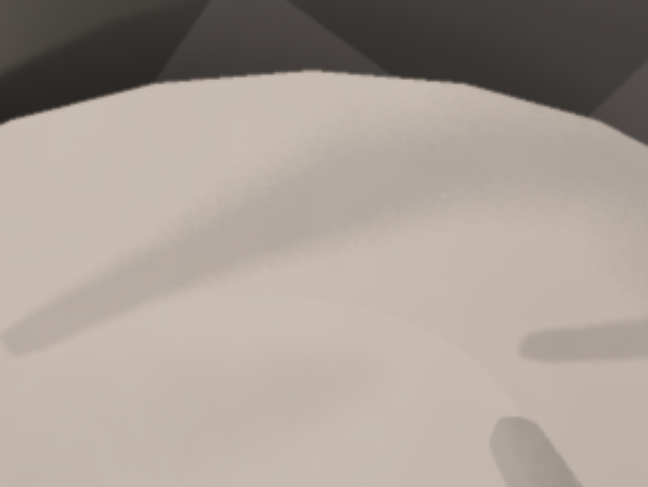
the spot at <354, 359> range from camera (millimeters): 131
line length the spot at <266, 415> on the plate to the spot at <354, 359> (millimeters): 21
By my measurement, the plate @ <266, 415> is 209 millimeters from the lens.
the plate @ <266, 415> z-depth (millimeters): 209
